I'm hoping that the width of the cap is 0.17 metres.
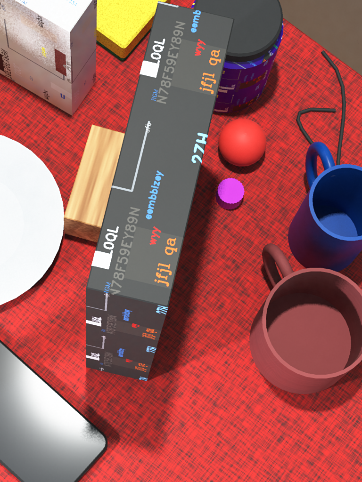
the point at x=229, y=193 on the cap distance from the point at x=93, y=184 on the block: 0.125 metres
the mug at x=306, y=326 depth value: 1.067 metres
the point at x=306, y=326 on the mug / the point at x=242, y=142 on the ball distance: 0.171 metres
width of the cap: 0.023 metres
